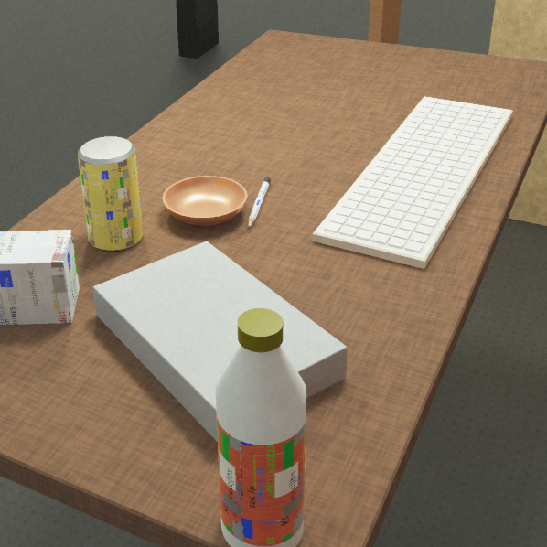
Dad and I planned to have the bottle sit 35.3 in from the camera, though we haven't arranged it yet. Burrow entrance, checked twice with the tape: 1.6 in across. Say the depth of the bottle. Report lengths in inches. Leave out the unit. 22.3
